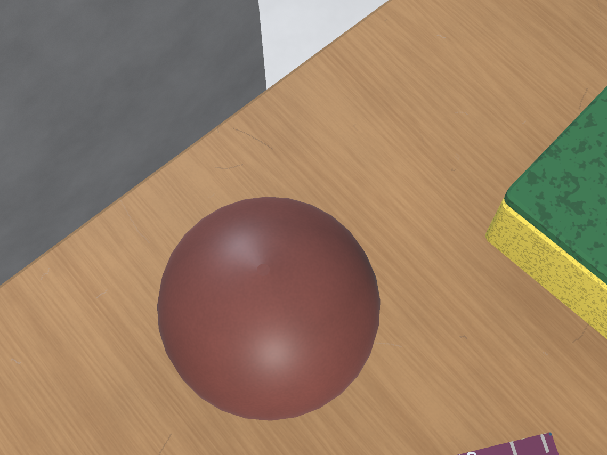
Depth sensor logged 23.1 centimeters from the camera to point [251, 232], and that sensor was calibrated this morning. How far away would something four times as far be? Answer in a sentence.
Going by the figure you gave, it's 92.4 centimeters.
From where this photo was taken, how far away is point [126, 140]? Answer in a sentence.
It's 73.1 centimeters away.
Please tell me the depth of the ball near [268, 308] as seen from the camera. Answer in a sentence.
That's 22.2 centimeters.
